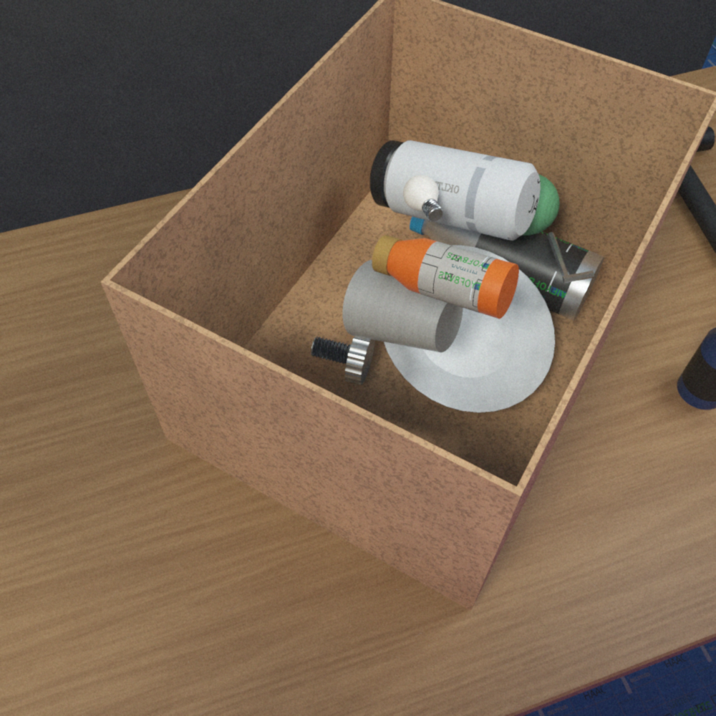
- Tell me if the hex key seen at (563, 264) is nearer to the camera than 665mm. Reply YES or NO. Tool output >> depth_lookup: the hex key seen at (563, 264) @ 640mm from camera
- YES
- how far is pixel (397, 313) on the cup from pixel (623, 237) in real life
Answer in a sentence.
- I get 268mm.
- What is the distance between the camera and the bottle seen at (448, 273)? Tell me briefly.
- 524mm from the camera.
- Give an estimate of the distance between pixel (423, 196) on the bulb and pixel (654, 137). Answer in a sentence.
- It comes to 193mm.
